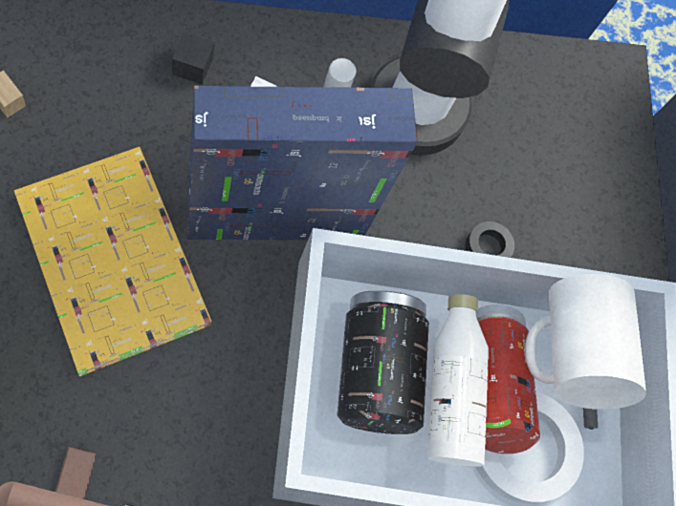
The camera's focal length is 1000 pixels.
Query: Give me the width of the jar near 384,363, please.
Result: ~85 millimeters
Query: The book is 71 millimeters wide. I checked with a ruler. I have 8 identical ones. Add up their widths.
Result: 568 millimeters
